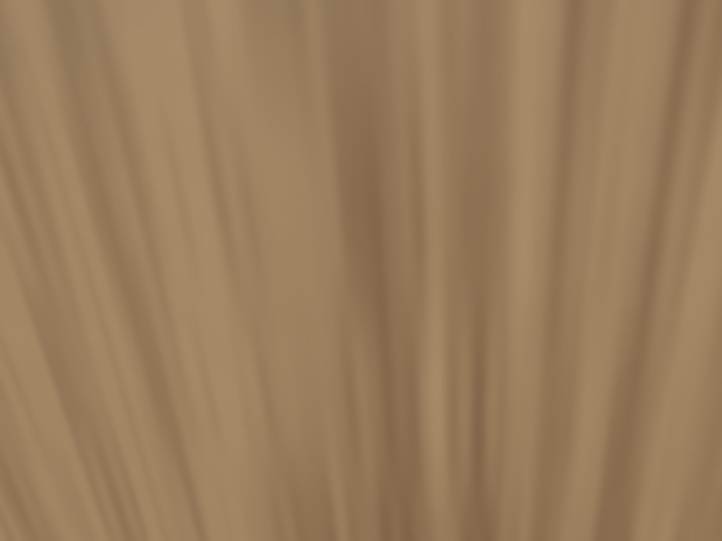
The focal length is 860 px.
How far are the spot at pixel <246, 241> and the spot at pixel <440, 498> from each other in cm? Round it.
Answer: 5
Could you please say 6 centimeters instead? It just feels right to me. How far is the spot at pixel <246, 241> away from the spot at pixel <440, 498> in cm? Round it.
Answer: 5
